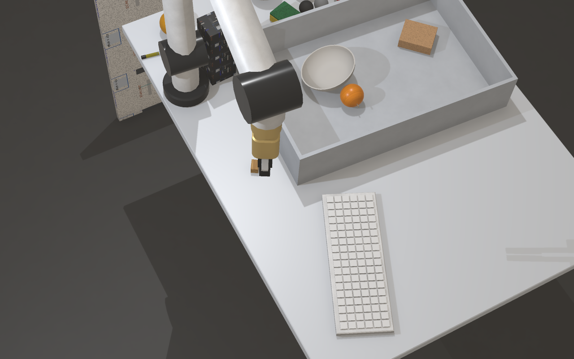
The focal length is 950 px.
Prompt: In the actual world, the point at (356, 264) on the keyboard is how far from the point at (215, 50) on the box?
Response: 0.63 meters

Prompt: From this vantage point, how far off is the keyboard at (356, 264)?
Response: 2.19 meters

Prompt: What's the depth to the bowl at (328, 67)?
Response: 2.48 meters

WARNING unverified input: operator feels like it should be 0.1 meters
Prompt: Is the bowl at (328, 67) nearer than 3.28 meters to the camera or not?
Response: yes

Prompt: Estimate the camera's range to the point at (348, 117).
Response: 2.41 meters

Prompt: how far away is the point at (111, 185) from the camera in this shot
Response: 3.09 meters

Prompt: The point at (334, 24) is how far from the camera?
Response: 2.52 meters

